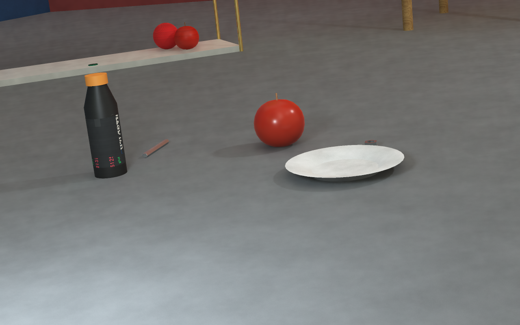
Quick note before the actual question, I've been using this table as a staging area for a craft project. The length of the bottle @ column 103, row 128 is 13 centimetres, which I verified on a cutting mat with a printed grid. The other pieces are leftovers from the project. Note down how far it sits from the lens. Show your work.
Real size = 13.0 cm (as stated)
Opposite edges: (95, 73), (111, 177)
Size in the image = √((111 - 95)² + (177 - 73)²) = 105 px
Focal length ≈ 850 px
Depth = focal length × real size / size in the image = 850 × 13.0 / 105 = 105.2 cm
